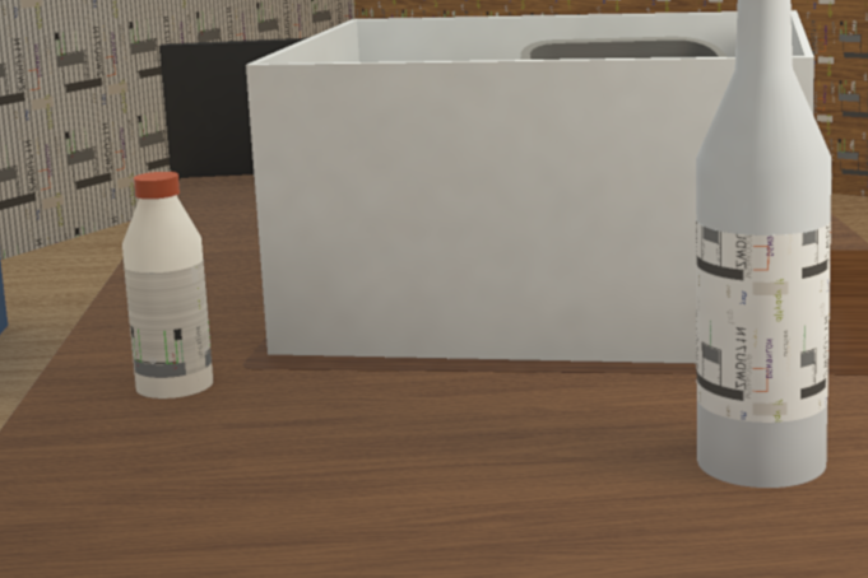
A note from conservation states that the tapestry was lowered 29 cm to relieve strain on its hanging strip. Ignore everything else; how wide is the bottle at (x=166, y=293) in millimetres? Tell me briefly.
Roughly 53 mm.
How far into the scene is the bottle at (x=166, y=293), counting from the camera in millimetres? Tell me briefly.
Its depth is about 992 mm.
